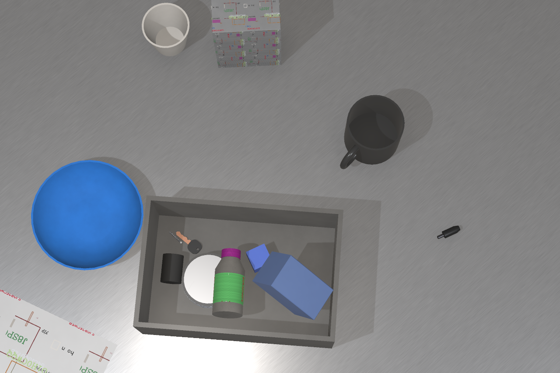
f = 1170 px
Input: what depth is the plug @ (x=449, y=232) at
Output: 1.87 m
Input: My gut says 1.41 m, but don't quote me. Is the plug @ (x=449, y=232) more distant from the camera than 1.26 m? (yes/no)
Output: yes
